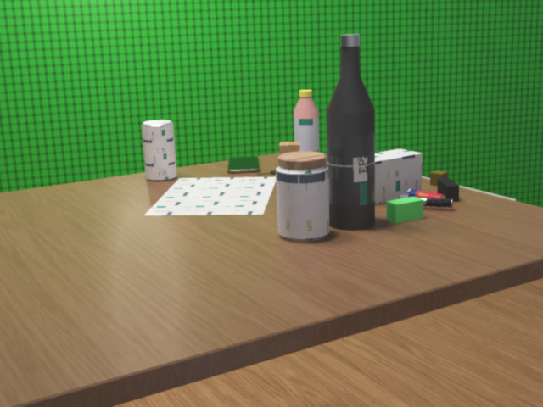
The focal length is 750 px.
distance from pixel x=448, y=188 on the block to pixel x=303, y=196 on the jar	13.5 inches
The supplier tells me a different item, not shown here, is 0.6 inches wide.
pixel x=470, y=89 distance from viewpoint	162.9 inches
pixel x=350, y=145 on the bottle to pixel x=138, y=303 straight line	16.7 inches
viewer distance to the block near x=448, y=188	52 inches
